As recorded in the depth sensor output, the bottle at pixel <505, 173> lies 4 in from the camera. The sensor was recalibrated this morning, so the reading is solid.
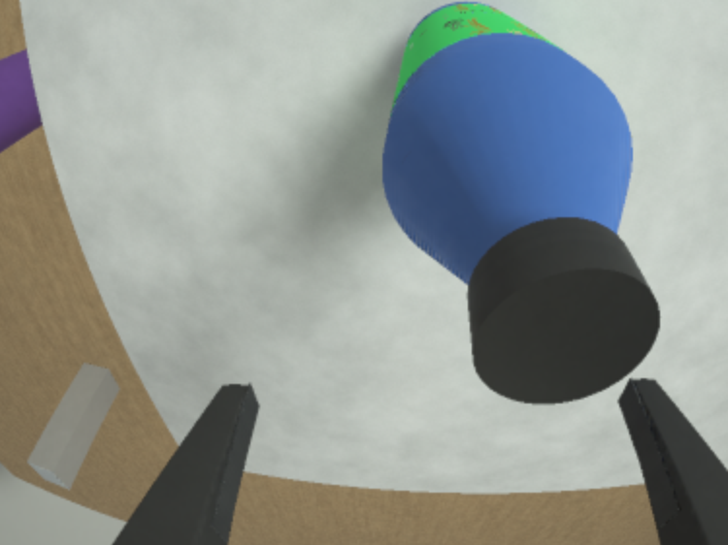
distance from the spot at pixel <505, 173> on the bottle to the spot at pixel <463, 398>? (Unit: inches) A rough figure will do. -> 18 in
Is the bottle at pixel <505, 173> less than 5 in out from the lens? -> yep
